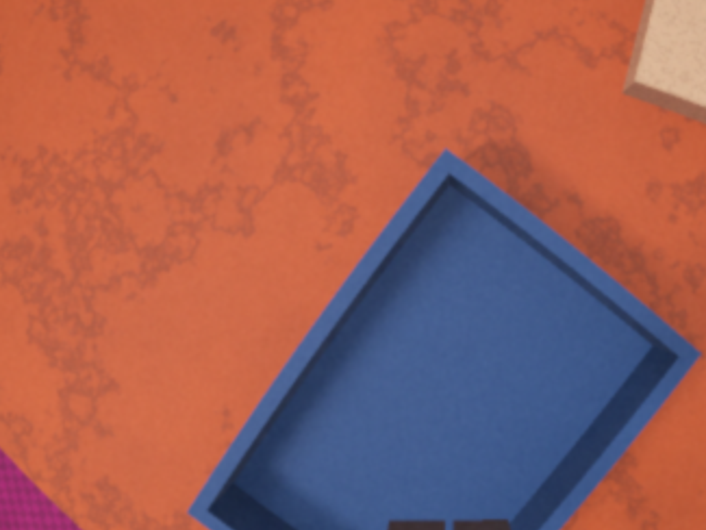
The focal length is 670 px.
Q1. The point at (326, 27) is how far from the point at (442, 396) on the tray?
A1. 6.2 inches.

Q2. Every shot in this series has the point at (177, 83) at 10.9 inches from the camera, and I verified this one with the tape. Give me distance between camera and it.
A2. 10.9 inches.

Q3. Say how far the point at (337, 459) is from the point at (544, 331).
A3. 3.8 inches.

